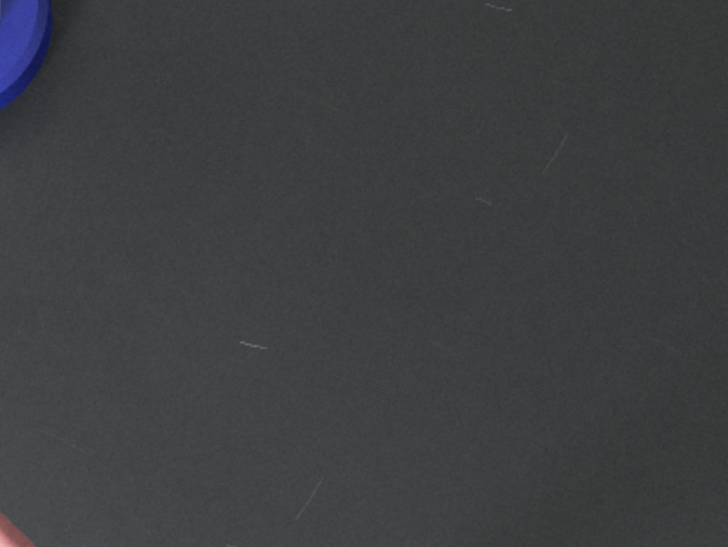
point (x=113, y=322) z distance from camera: 1.2 m
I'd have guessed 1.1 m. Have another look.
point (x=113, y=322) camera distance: 1.2 m
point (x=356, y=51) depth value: 1.2 m
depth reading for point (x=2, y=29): 1.2 m
